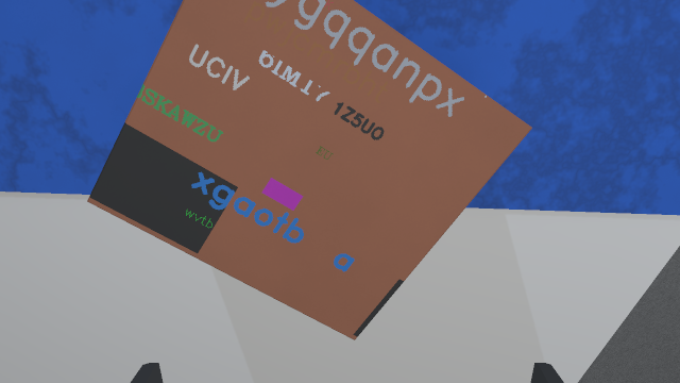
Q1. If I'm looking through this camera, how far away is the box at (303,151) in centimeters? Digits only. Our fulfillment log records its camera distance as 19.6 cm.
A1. 19.6

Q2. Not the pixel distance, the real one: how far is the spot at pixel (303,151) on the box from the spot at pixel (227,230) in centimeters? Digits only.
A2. 5.2

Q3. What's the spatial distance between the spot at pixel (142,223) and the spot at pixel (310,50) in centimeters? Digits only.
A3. 10.9

